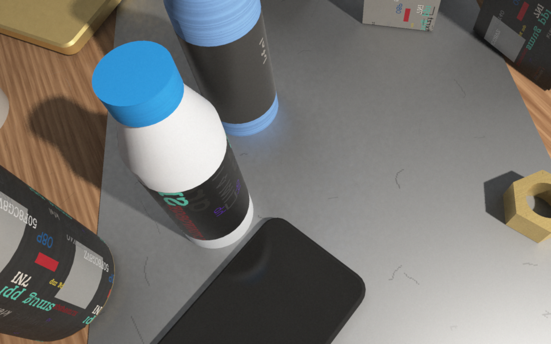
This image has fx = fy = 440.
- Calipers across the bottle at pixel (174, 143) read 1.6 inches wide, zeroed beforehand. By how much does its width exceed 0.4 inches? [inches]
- 1.2 inches
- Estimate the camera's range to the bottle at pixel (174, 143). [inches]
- about 6.3 inches
